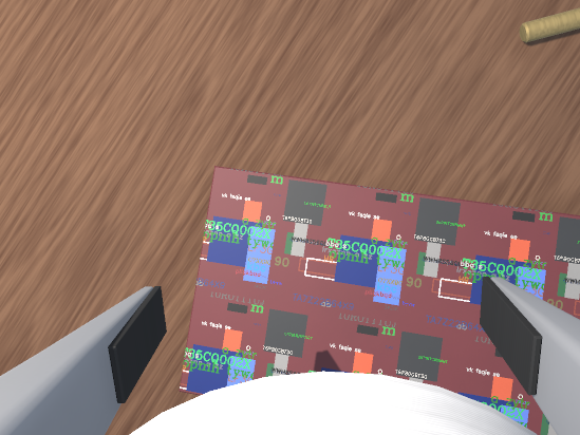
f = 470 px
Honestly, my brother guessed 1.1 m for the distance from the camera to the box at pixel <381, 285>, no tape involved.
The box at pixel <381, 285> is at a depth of 0.252 m.
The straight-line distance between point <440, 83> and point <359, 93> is 0.048 m.
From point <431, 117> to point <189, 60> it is 0.156 m.
